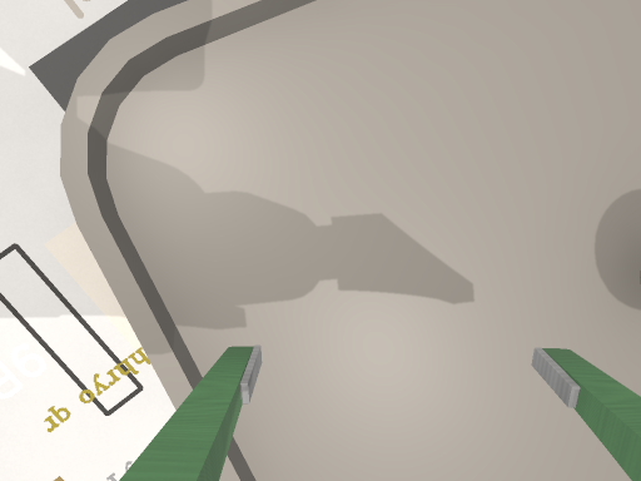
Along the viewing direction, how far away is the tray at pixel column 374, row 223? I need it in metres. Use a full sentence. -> Relative to the camera, the tray at pixel column 374, row 223 sits at a depth of 0.124 m.
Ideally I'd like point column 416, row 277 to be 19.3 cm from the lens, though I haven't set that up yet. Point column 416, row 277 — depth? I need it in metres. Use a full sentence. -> Seen from the camera, point column 416, row 277 lies at a depth of 0.128 m.
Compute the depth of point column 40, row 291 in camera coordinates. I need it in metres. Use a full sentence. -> Measured from the camera, point column 40, row 291 is 0.114 m away.
